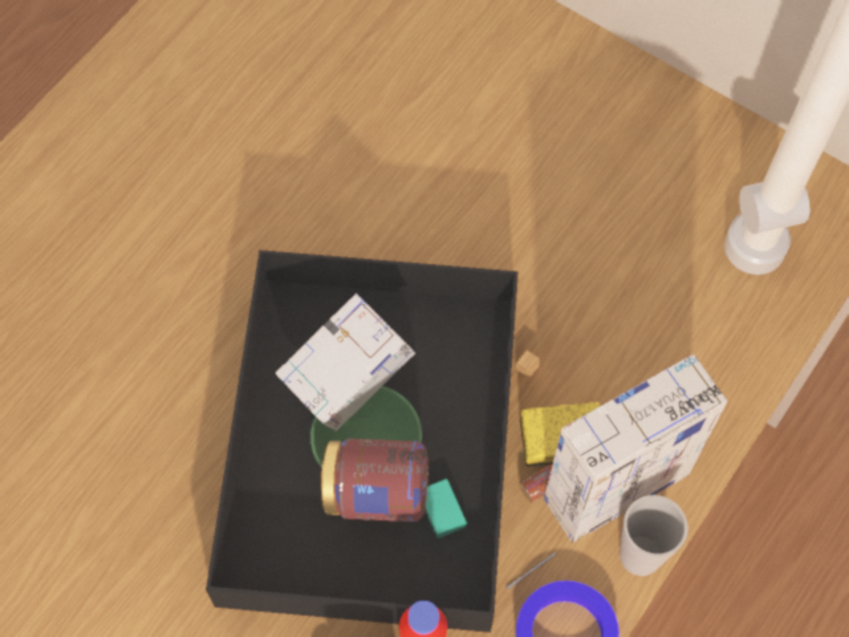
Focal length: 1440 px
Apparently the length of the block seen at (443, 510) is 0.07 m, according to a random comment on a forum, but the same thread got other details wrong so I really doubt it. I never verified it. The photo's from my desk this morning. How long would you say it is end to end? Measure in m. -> 0.05 m
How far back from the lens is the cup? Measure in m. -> 1.57 m
